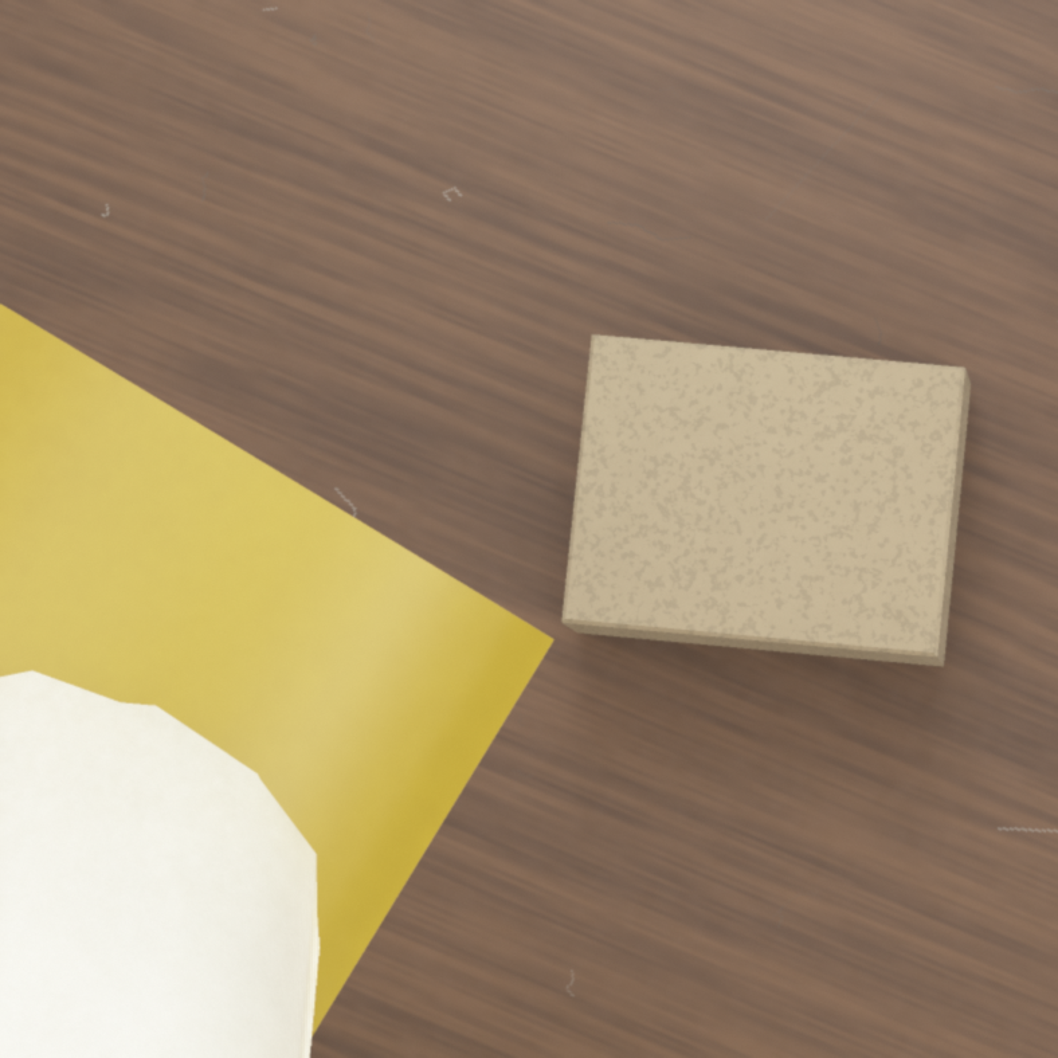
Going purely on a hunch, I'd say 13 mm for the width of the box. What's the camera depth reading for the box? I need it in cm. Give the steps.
Real span ≈ 7.8 cm
Edges: (576, 482), (958, 517)
Span in pixels = √((958 - 576)² + (517 - 482)²) = 384 px
Focal length ≈ 4830 px
Depth = focal length · real span / span in pixels = 4830 · 7.8 / 384 = 98.1 cm
